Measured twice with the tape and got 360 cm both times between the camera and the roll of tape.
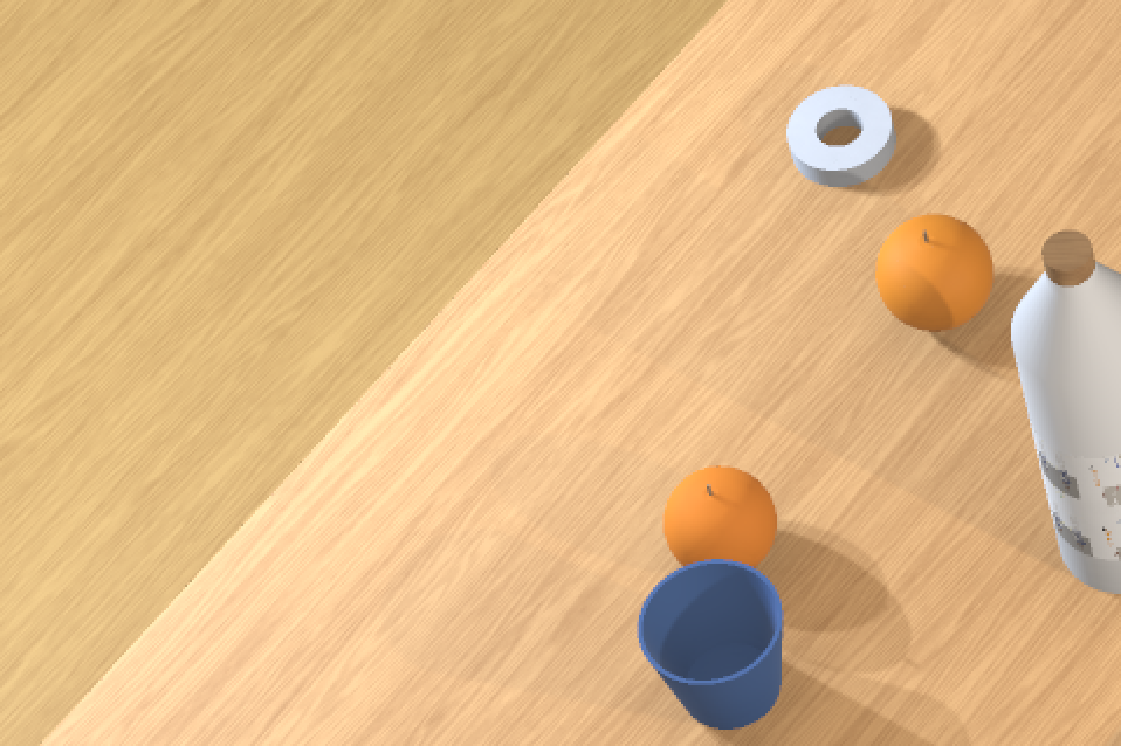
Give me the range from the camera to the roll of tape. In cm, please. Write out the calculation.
Distance ≈ 360.0 cm (given)
So the depth is 360.0 cm.
